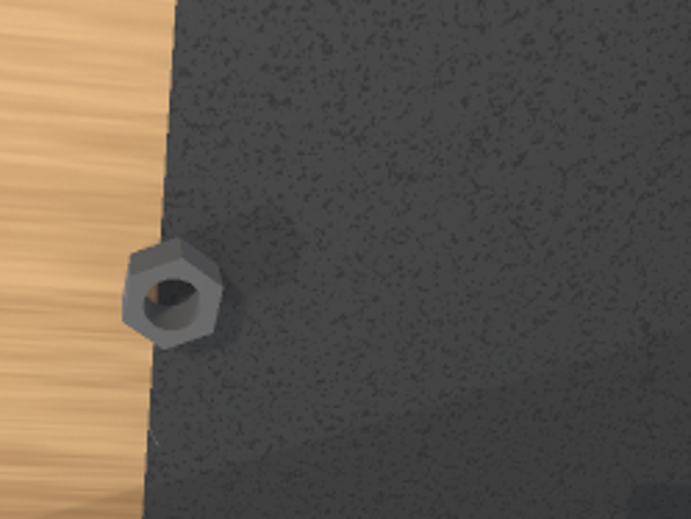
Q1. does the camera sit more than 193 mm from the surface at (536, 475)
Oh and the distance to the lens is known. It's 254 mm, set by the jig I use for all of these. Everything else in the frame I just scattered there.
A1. Yes.

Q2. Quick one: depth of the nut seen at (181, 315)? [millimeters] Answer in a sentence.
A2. The depth is 202 mm.

